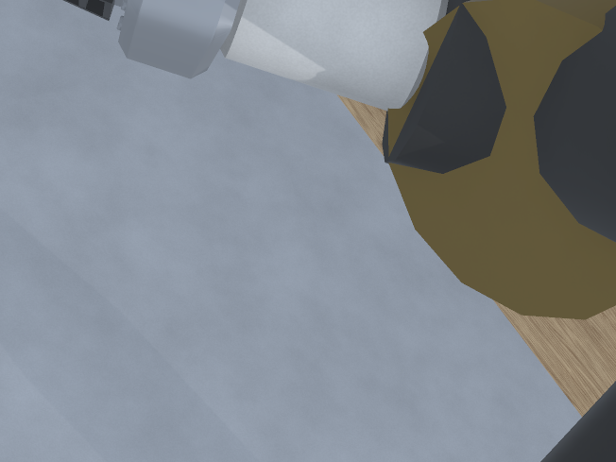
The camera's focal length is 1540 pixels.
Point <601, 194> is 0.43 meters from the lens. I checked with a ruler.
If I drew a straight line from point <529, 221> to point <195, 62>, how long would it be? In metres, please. It comes to 0.12 meters.
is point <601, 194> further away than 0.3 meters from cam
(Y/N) Y
